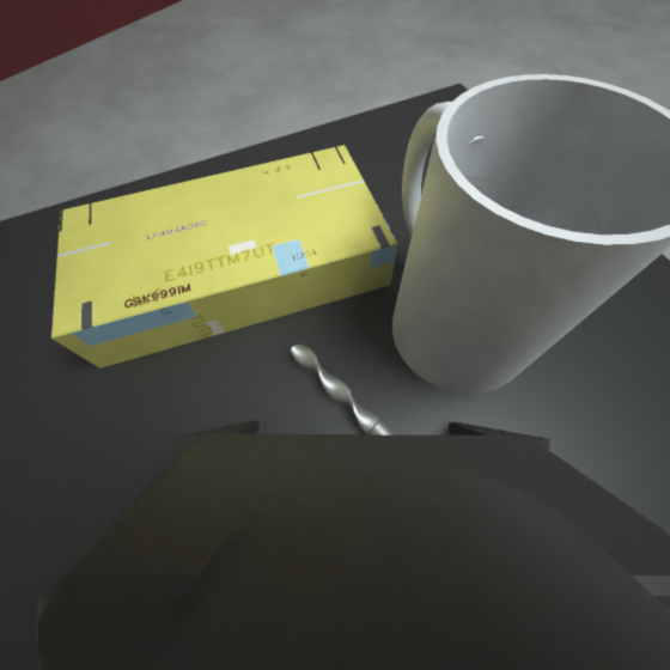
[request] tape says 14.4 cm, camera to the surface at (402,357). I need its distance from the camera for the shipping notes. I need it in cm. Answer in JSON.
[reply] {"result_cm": 14.4}
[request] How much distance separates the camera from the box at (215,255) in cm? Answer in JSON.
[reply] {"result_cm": 13.6}
